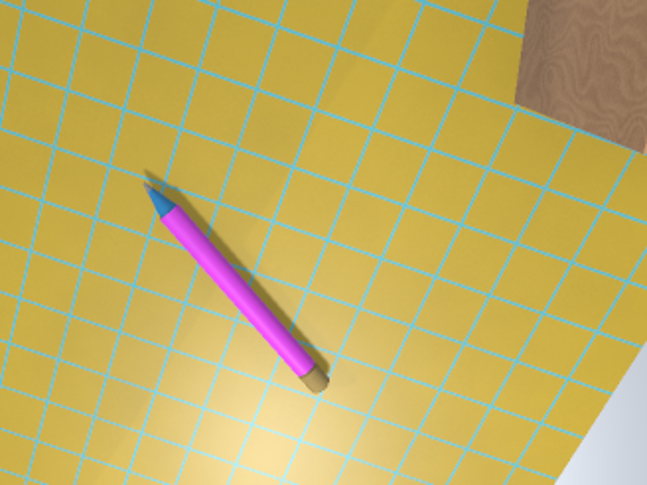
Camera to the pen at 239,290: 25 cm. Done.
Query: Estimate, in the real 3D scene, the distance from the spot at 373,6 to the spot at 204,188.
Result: About 7.9 cm
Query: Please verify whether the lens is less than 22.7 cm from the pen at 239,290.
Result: Nope
